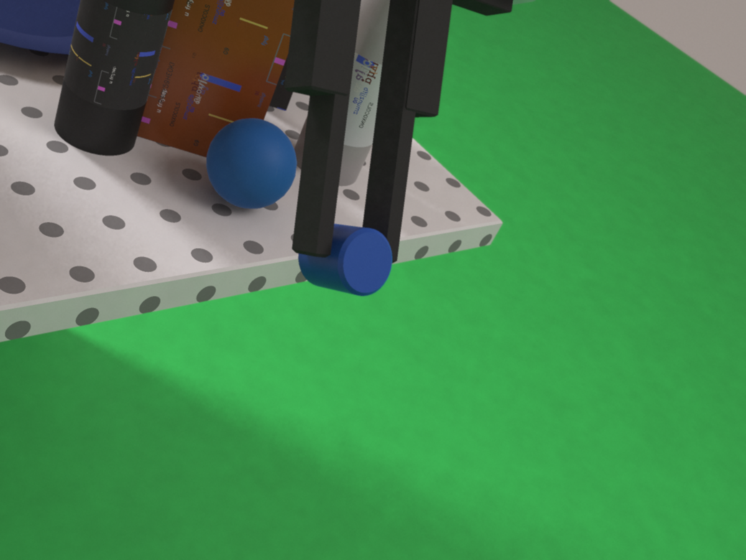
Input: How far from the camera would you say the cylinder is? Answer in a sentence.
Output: Measured from the camera, the cylinder is 33.3 cm away.
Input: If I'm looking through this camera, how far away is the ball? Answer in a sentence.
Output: The distance from the camera to the ball is 64 cm.
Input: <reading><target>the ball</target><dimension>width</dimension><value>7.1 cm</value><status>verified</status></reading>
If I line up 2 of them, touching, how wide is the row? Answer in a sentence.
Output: That would be 14.2 cm.
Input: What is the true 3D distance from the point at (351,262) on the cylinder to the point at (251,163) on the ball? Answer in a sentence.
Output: Measured point to point, the point at (351,262) on the cylinder and the point at (251,163) on the ball are 35.7 cm apart.
